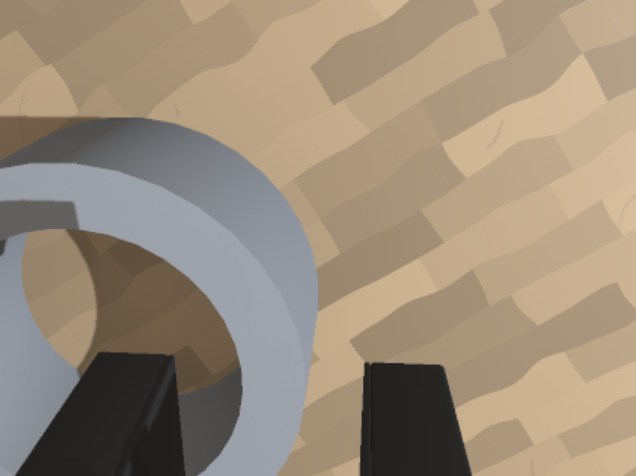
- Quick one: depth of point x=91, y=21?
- Close to 185mm.
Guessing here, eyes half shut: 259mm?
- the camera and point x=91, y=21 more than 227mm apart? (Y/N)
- N
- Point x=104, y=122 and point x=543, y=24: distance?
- It's about 118mm.
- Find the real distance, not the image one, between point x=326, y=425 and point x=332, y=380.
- That's roughly 17mm.
